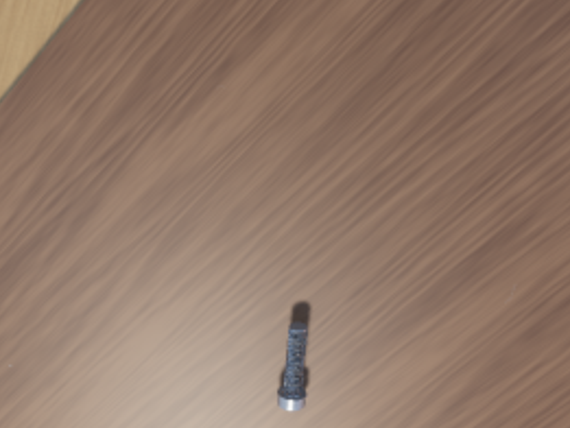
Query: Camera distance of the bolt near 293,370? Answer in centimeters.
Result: The bolt near 293,370 sits about 24.9 cm away.
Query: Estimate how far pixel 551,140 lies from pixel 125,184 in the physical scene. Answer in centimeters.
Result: I get 11.9 cm.
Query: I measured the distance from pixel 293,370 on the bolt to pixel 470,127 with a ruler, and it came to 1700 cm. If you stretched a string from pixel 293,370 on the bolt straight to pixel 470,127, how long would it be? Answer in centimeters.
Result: It looks closer to 8.9 cm, so I'd double-check that 1700 cm.
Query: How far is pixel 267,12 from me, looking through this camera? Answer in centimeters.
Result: Around 21.7 cm.
